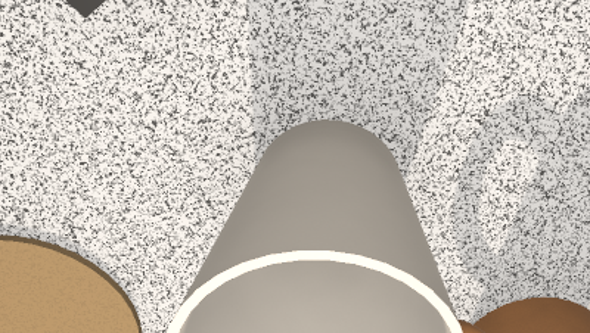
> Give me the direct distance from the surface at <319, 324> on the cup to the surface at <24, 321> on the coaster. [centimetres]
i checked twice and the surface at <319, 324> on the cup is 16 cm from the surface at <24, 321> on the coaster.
16 cm
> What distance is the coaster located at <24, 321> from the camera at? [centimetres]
34.7 cm
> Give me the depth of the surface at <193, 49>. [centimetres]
27.7 cm
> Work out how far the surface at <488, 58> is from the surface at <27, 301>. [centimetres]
24.3 cm
